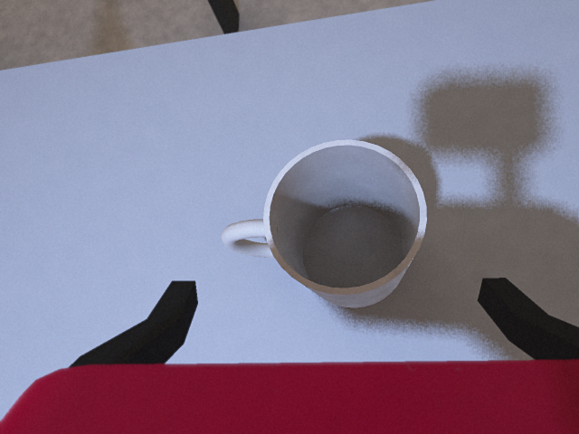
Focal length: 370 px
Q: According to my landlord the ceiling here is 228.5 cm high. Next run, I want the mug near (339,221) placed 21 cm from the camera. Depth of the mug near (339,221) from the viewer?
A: about 27.4 cm
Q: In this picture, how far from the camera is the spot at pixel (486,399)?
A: about 6.2 cm
